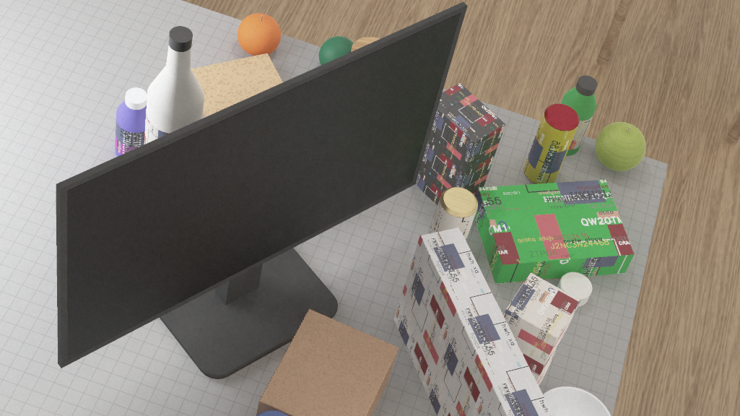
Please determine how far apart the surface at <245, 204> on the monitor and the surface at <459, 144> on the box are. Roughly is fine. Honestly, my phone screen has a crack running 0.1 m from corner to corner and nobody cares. 0.4 m
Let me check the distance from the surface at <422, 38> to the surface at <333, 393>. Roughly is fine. 0.5 m
